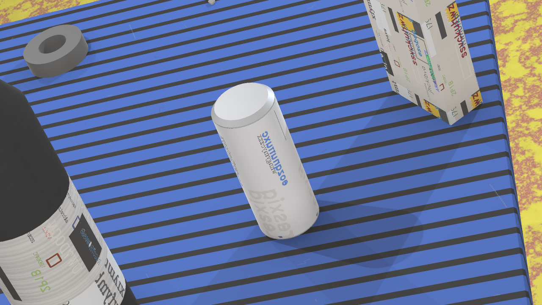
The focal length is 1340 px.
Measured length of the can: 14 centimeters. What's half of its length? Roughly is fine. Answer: 7 centimeters
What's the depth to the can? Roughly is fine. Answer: 107 centimeters
